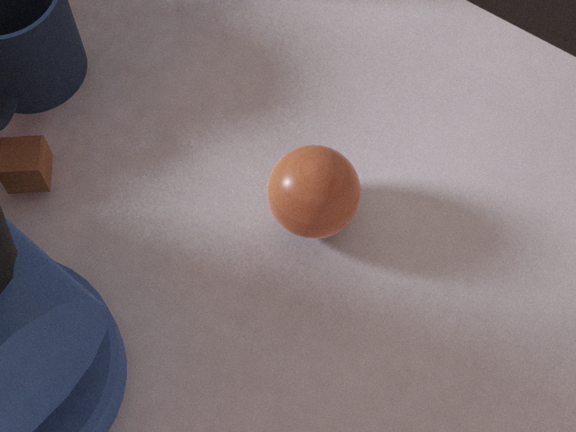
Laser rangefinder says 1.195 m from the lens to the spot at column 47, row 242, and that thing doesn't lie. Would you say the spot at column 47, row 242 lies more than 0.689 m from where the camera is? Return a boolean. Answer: True
